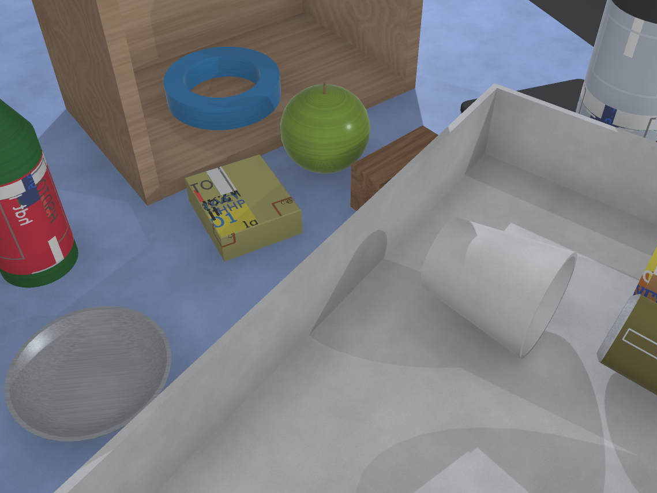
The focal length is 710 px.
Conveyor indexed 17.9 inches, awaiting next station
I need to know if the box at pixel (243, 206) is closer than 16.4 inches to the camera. No
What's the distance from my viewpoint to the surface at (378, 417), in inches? 18.7
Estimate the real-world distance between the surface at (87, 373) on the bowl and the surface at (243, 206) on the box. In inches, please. 7
